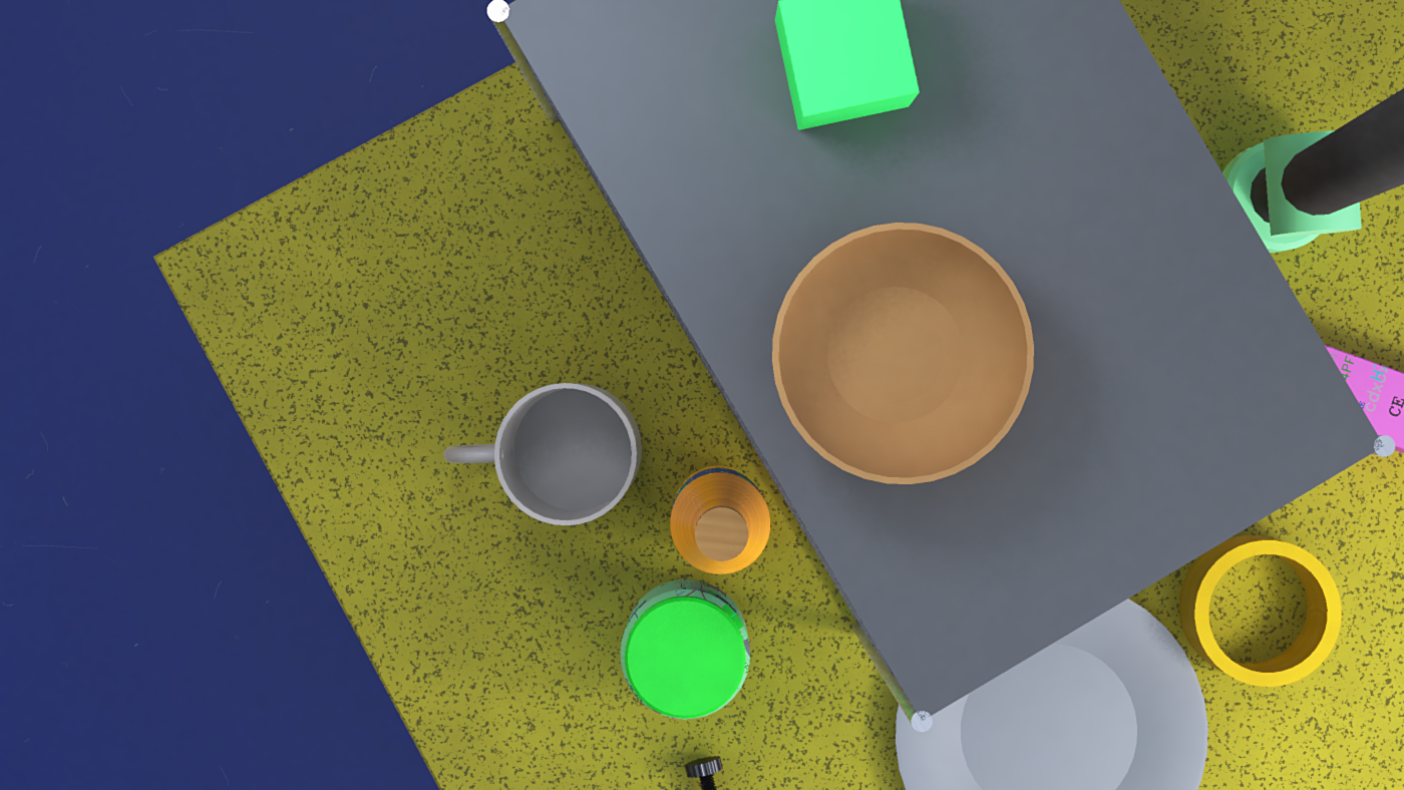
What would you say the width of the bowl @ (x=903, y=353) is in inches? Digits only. 4.7
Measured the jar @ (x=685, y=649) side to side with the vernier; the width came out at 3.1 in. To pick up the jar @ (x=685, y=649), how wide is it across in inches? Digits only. 3.1
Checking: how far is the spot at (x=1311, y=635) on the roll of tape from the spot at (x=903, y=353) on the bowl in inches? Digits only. 20.6
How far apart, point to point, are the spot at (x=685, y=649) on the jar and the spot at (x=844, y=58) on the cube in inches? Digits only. 19
